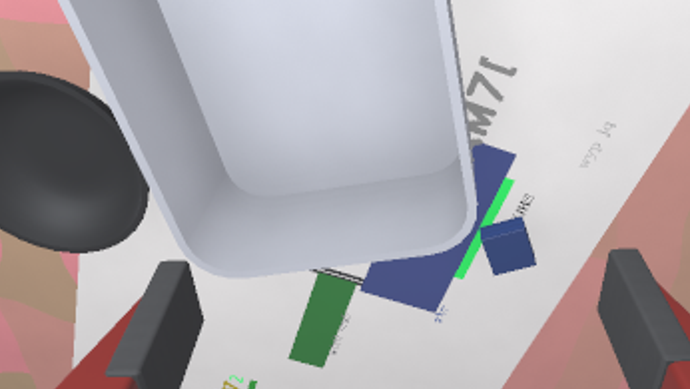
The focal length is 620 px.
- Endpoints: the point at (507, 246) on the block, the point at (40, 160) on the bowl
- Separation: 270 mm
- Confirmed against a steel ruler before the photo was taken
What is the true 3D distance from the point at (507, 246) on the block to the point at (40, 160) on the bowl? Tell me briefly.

270 mm

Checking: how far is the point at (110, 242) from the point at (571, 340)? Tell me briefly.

Straight line: 294 mm.

